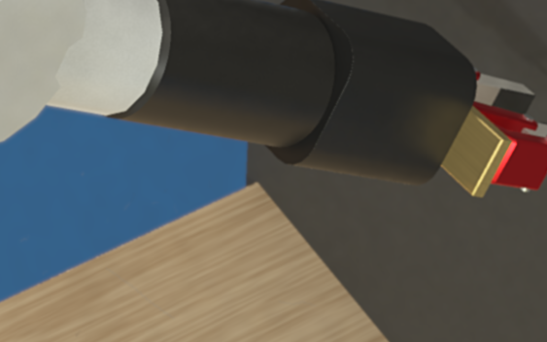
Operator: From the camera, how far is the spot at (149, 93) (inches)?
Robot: 30.5
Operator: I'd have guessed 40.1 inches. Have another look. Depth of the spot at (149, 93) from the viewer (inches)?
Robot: 30.5
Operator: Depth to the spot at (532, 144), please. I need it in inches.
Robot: 34.1
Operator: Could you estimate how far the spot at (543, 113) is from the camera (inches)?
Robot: 39.3
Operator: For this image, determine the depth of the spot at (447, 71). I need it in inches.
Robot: 33.4
